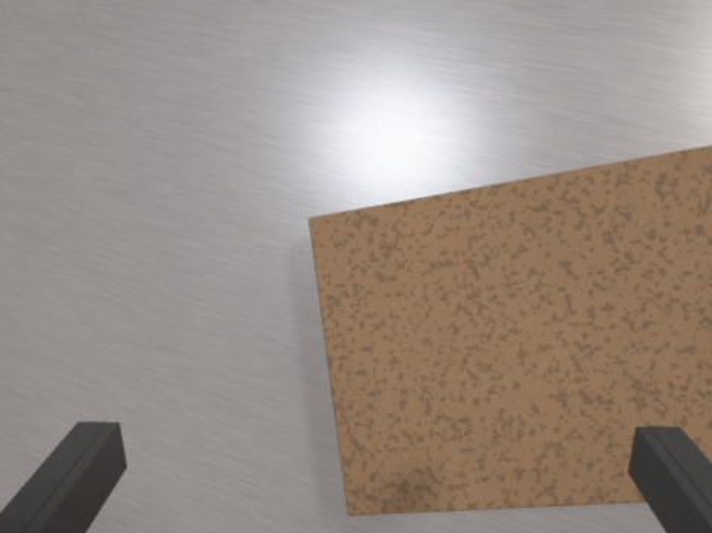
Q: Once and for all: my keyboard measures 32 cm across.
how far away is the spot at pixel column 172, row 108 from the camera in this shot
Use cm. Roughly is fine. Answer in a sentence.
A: The camera sees the spot at pixel column 172, row 108 at a depth of 24 cm.
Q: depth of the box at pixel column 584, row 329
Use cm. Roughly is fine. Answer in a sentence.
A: The camera sees the box at pixel column 584, row 329 at a depth of 17 cm.
